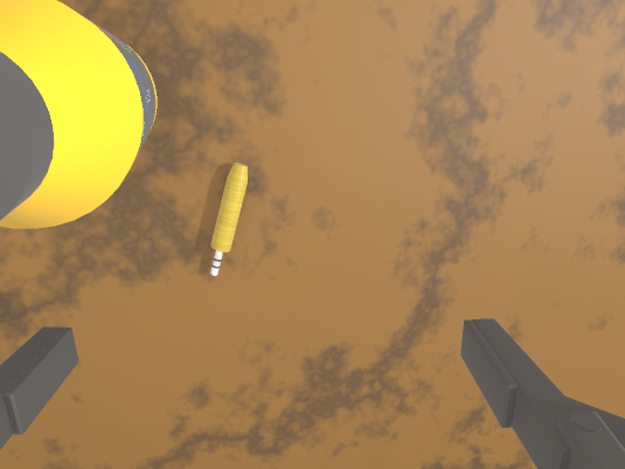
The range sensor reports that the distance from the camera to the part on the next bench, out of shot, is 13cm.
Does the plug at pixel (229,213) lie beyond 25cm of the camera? nope
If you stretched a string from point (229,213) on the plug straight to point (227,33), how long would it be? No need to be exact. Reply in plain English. Close to 8cm.
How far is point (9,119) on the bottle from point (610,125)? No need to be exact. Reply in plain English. I'd say 29cm.
